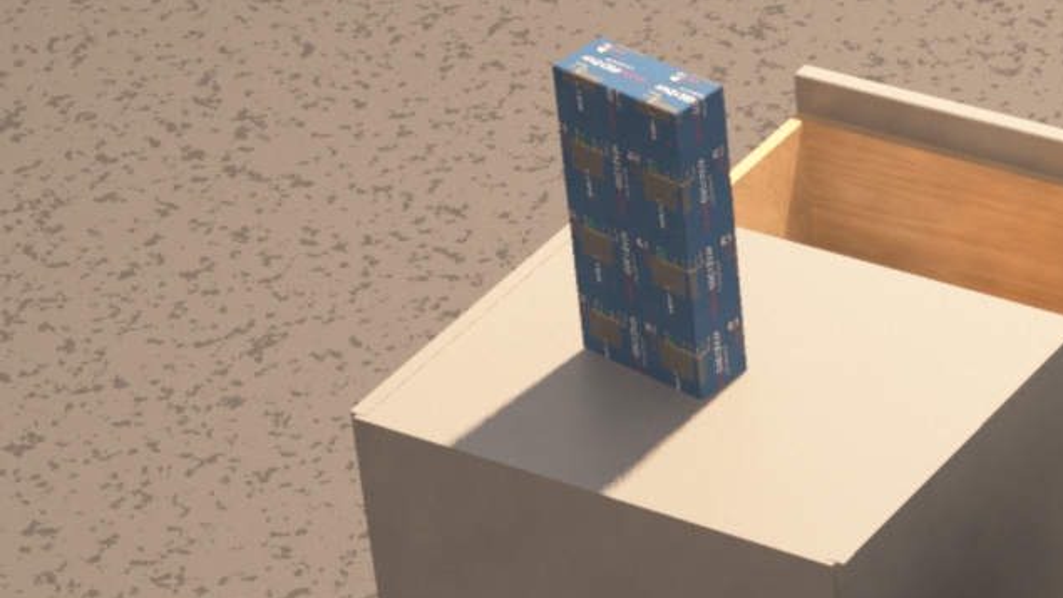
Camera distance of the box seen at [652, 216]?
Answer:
The box seen at [652, 216] sits 236 centimetres from the camera.
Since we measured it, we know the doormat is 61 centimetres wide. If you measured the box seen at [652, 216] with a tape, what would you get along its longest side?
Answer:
The longest visible dimension of the box seen at [652, 216] is 18 centimetres.
